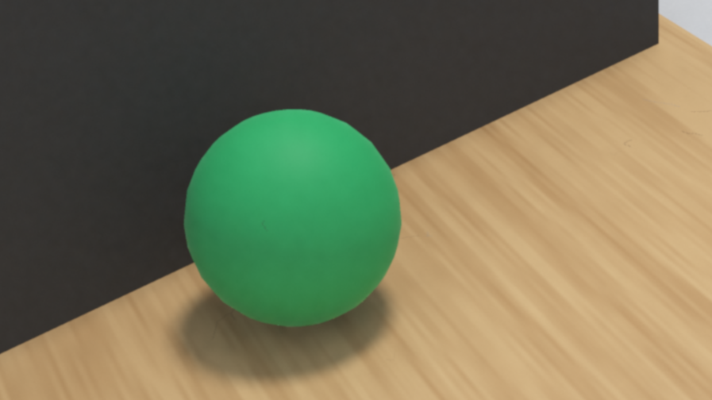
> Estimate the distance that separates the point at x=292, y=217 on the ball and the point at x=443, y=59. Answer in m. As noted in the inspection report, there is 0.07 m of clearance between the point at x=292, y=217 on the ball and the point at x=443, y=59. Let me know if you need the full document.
Straight line: 0.07 m.
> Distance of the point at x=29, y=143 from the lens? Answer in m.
Depth: 0.24 m.
